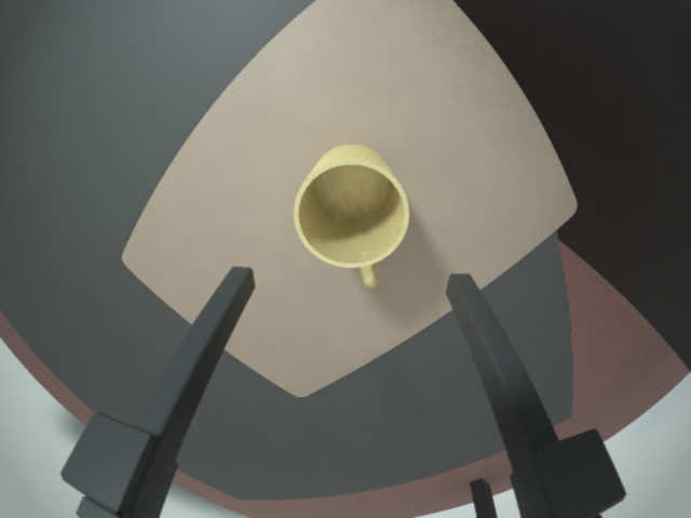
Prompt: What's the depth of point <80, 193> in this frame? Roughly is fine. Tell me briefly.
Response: About 0.25 metres from the camera.

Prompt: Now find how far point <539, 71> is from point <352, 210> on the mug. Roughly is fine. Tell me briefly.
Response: Around 0.66 metres, point to point.

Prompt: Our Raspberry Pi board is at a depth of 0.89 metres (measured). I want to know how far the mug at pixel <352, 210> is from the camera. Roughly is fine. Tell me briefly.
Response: Roughly 0.25 metres from the viewpoint.

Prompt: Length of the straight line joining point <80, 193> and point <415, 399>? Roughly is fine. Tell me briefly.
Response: The distance is about 0.55 metres.

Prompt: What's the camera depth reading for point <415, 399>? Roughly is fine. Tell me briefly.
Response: I'd estimate 0.39 metres.

